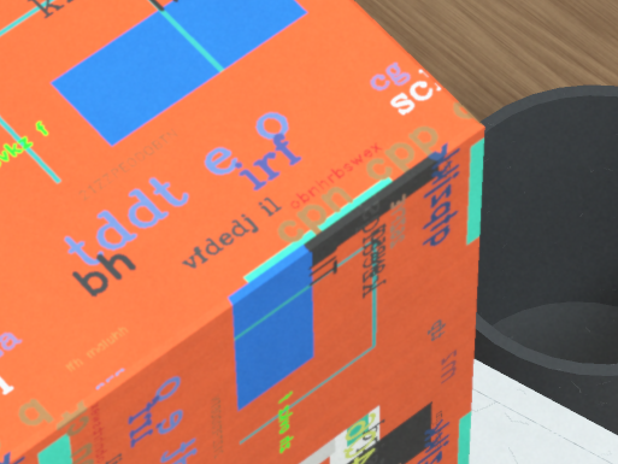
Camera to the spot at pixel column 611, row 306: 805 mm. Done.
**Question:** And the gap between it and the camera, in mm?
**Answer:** 805 mm

